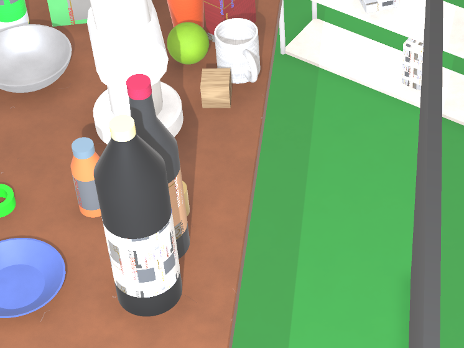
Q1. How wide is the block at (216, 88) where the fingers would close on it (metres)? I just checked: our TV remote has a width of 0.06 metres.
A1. Edge to edge, the block at (216, 88) spans 0.05 metres.

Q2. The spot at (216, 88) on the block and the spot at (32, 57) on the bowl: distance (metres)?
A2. Straight-line distance, the spot at (216, 88) on the block to the spot at (32, 57) on the bowl: 0.33 metres.

